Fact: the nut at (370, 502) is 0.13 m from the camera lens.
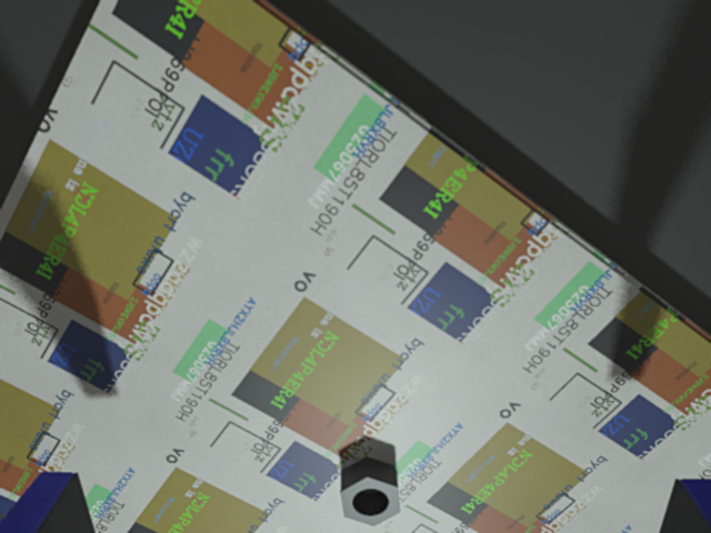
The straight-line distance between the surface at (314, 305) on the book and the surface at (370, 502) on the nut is 0.052 m.
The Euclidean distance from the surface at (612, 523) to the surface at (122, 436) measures 0.119 m.
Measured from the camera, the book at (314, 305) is 0.113 m away.
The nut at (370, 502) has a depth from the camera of 0.13 m.
